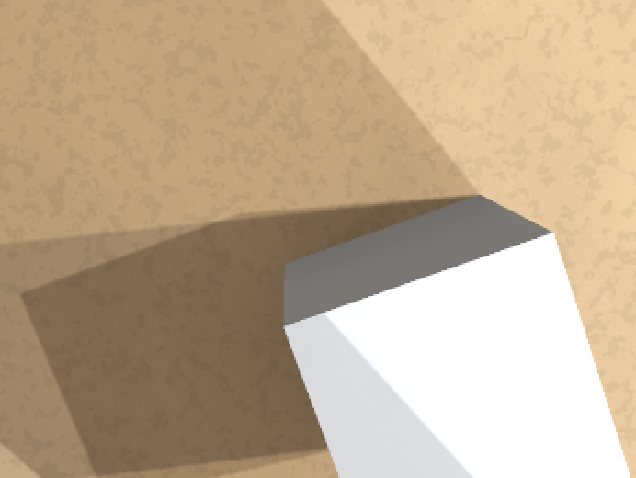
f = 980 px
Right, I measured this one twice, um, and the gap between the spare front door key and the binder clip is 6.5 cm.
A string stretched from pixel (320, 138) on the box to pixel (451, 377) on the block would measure 8 cm.
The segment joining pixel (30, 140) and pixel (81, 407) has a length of 7 cm.
